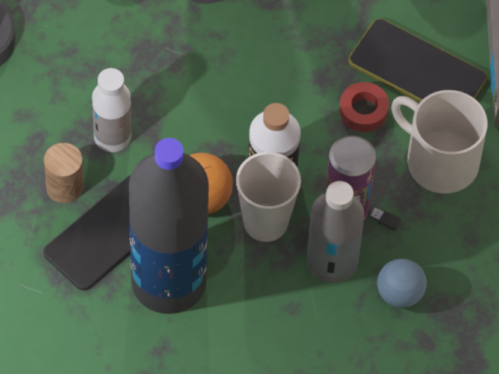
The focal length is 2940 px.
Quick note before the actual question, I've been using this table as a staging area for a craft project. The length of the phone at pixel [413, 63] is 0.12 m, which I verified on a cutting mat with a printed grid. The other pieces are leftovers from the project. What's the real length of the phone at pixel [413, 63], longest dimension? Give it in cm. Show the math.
True size ≈ 12.0 cm (from the question)
No estimate is needed, so the answer is 12.0 cm.
